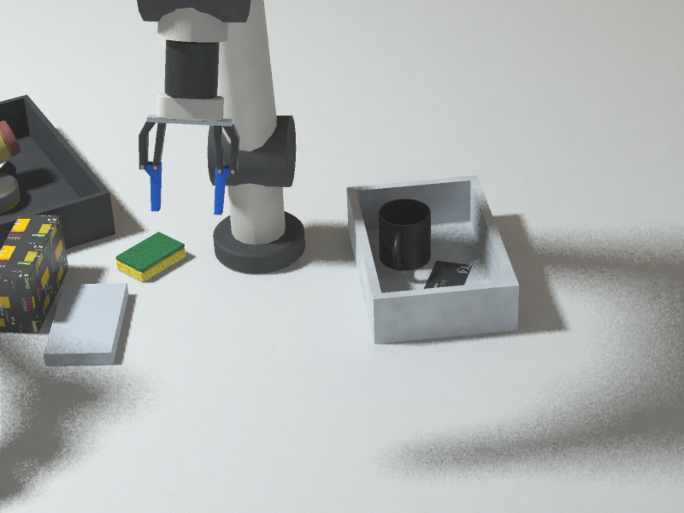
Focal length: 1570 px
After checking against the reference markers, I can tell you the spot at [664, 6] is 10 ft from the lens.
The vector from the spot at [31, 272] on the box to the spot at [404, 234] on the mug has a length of 1.7 ft.
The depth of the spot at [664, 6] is 10 ft.
